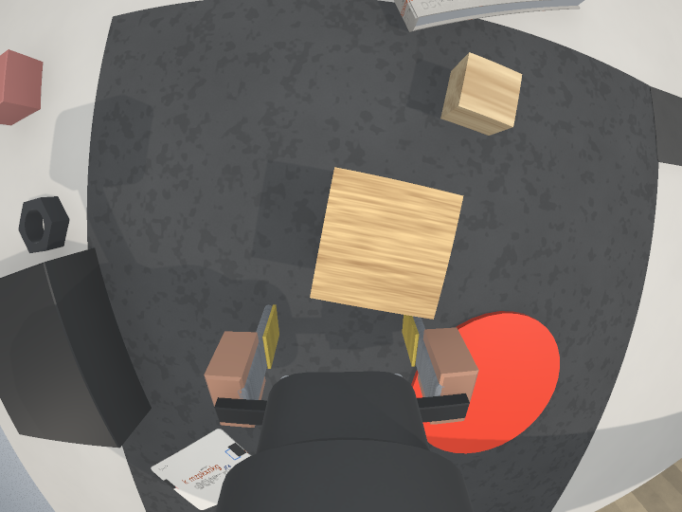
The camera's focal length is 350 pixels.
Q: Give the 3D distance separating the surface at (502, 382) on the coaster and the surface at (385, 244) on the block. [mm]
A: 127
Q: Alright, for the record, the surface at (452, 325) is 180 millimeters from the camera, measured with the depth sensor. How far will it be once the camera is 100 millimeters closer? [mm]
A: 80
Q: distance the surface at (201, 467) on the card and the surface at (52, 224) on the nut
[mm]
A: 188
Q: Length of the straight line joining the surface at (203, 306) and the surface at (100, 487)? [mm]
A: 238
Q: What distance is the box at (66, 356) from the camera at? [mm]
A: 135
